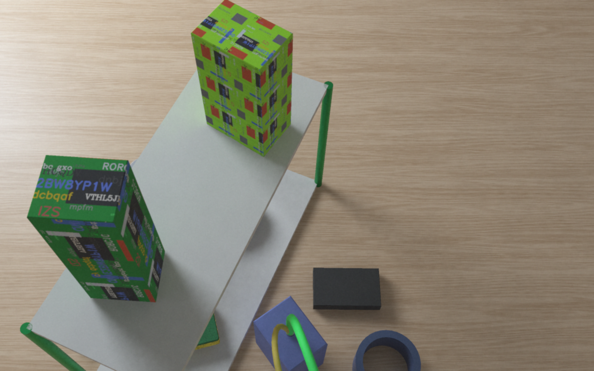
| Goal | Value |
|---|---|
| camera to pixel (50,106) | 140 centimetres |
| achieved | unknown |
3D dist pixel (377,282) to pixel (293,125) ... 32.7 centimetres
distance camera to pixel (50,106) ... 120.7 centimetres
